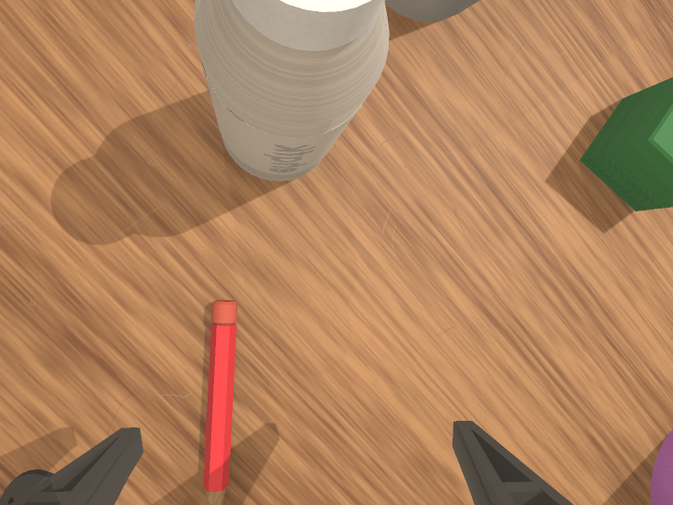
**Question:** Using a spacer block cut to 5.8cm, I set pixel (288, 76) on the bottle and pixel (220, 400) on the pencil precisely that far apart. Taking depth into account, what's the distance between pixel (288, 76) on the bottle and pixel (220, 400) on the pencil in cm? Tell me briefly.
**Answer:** 5.8cm, going by the figure you gave.

